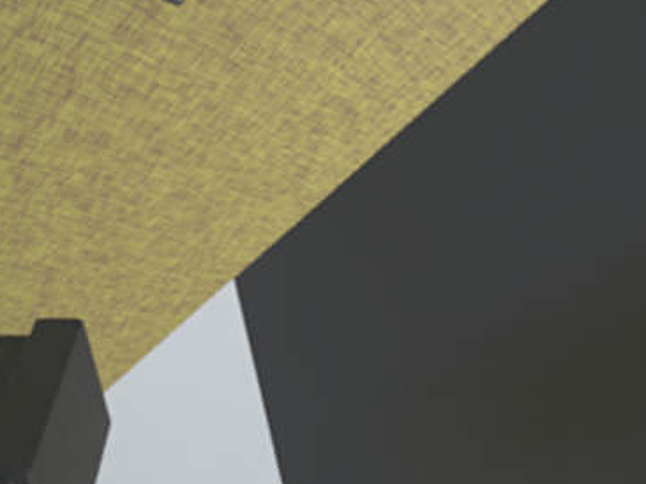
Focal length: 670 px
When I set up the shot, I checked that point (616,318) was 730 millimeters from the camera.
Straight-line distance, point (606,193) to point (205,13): 547 millimeters.
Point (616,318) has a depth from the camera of 730 millimeters.
